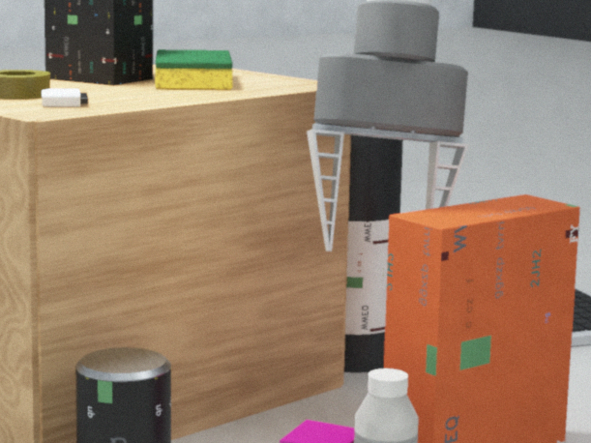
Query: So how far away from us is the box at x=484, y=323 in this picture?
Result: 1197 mm, roughly.
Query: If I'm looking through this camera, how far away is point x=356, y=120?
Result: I'd estimate 1219 mm.
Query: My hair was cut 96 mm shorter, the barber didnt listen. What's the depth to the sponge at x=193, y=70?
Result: About 1326 mm.
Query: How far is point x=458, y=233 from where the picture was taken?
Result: It's 1160 mm away.
